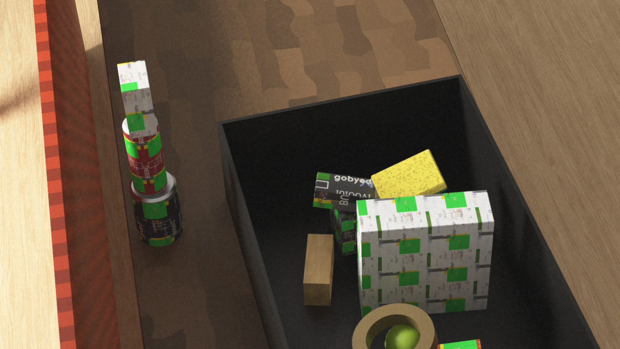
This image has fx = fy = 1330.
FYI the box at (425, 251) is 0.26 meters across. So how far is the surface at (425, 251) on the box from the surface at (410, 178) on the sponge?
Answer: 0.18 meters.
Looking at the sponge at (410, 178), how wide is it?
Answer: 0.08 meters.
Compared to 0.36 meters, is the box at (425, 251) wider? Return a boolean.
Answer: False
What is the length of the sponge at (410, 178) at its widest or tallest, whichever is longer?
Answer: 0.13 meters.
